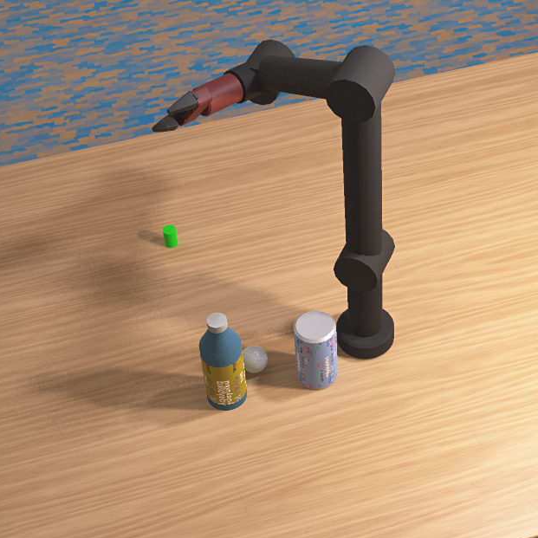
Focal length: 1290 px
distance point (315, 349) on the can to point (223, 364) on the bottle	0.14 m
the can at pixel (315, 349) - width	0.06 m
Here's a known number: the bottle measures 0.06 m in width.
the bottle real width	0.06 m
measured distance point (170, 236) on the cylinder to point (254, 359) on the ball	0.32 m
